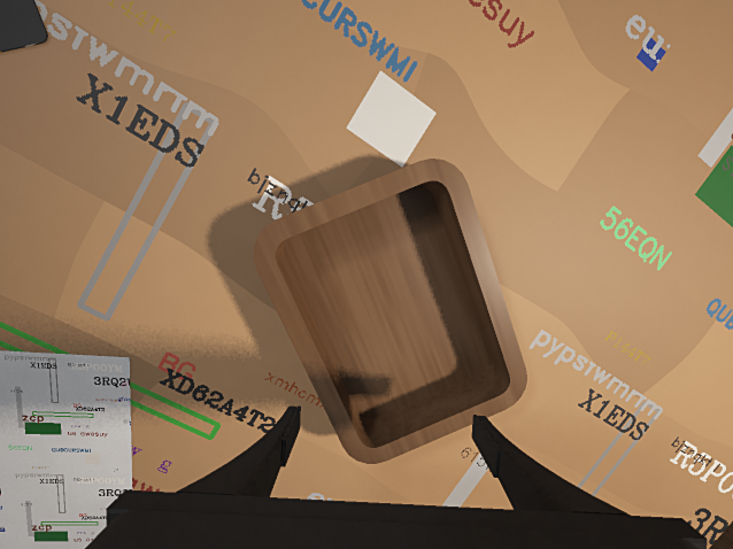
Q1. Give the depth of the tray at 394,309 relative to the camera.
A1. I'd estimate 14.6cm.

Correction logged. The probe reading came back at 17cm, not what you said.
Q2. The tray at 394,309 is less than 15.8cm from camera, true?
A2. no

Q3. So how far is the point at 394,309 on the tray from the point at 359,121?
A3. Straight line: 9.7cm.

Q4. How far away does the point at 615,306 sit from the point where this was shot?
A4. That's 18.7cm.

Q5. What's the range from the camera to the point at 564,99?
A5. 16.2cm.

